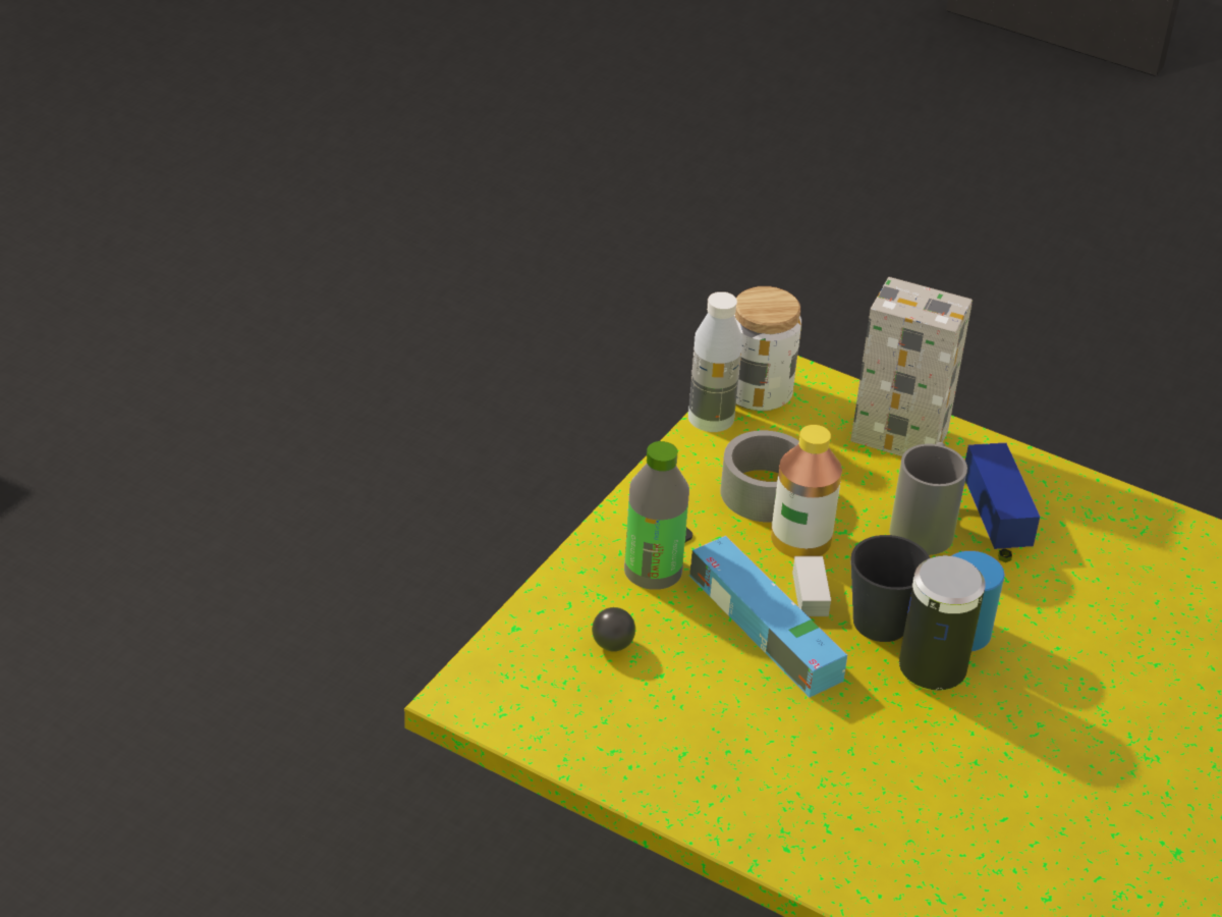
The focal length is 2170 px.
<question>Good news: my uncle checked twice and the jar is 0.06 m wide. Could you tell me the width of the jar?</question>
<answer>0.06 m</answer>
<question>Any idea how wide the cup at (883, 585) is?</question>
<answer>About 0.06 m</answer>
